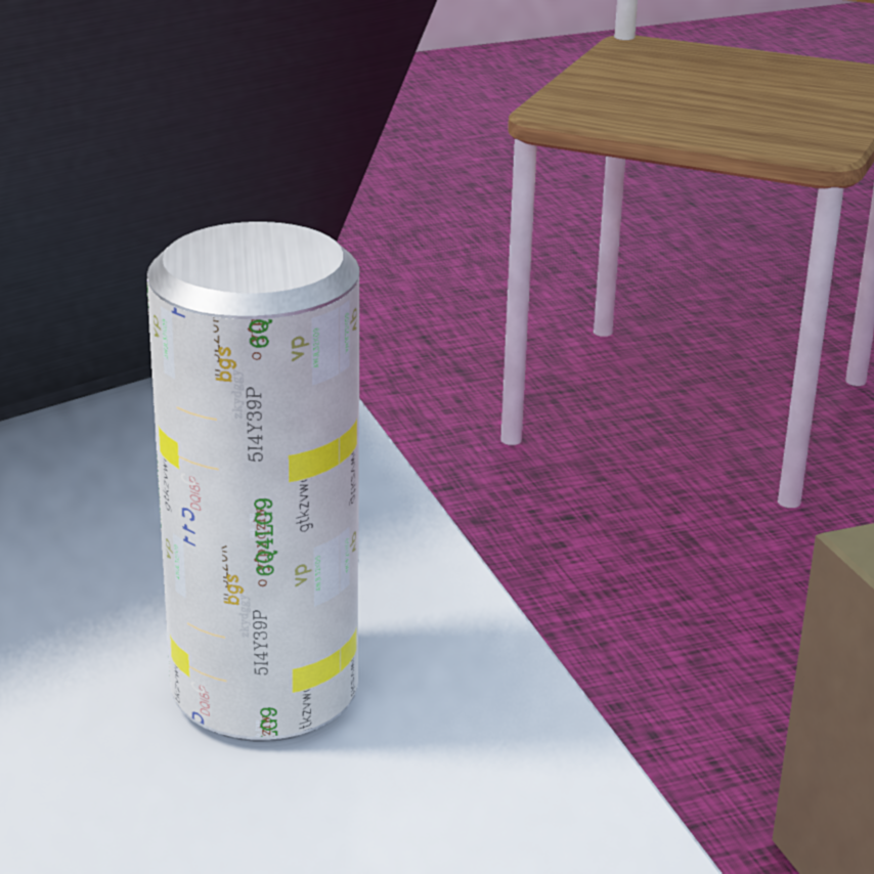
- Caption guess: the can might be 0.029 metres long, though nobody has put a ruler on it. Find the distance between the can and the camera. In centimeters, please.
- Approx. 45.9 centimeters
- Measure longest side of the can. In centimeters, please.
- Approx. 13.9 centimeters
